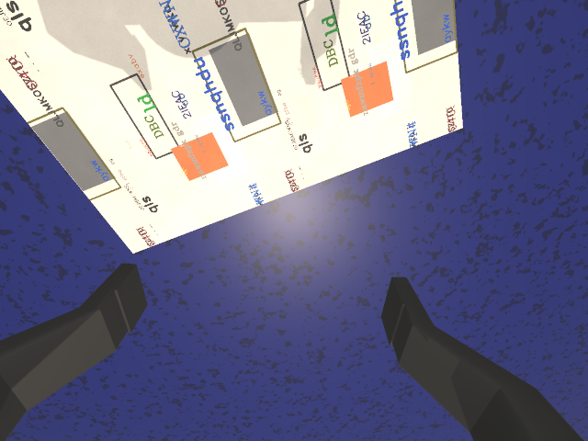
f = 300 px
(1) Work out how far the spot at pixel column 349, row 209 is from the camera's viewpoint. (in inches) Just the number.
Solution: 10.4
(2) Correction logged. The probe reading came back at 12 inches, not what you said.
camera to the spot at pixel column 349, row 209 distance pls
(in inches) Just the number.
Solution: 12
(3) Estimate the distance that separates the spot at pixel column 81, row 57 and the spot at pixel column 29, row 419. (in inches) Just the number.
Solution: 19.2
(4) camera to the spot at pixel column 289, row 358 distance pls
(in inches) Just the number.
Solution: 16.1
